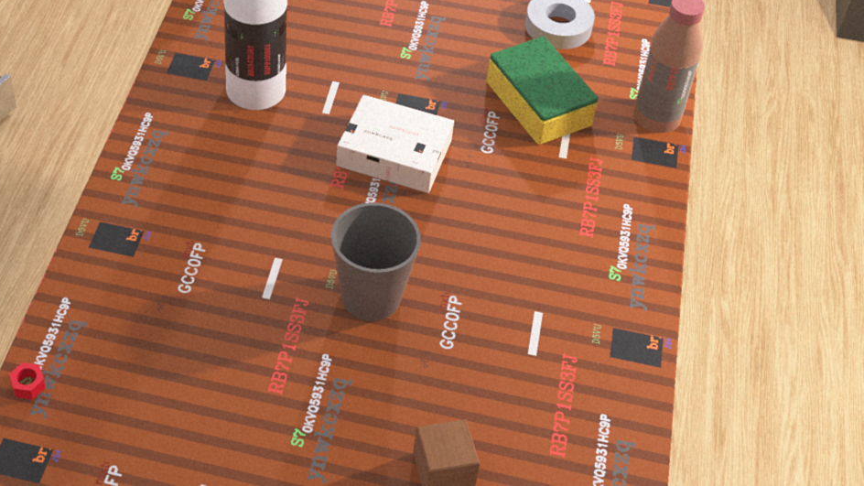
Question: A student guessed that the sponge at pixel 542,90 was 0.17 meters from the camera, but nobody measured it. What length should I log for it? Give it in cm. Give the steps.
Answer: Distance from the camera ≈ 140.9 cm
Opposite edges: (508, 48), (575, 130)
Size in the image = √((575 - 508)² + (130 - 48)²) = 106 px
Focal length ≈ 1430 px
Real size = distance from the camera × size in the image / focal length = 140.9 × 106 / 1430 = 10.4 cm
